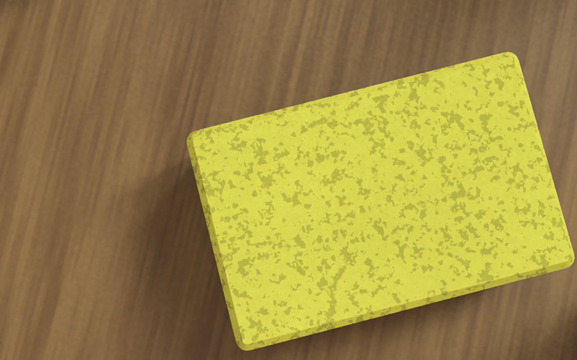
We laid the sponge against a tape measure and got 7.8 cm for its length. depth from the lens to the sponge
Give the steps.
Physical span ≈ 7.8 cm, as given
Edges: (211, 243), (546, 158)
Span in pixels = √((546 - 211)² + (243 - 158)²) = 346 px
Focal length ≈ 730 px
Depth = focal length · physical span / span in pixels = 730 · 7.8 / 346 = 16.5 cm
